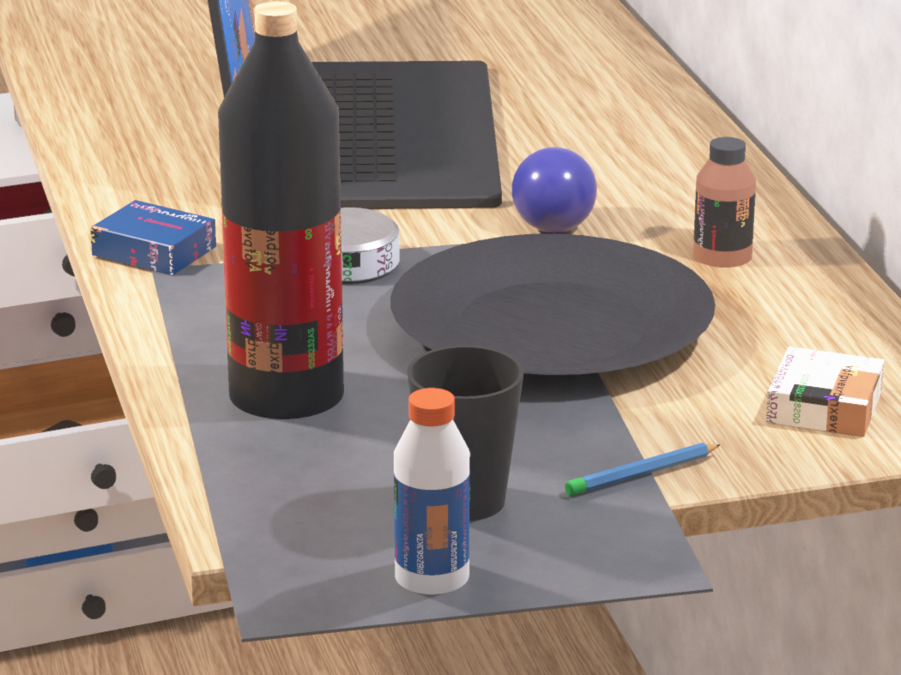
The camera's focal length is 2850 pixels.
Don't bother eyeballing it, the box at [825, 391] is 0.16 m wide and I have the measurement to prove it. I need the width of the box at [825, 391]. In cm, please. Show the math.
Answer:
Actual span = 16.0 cm (given)
So the width is 16.0 cm.
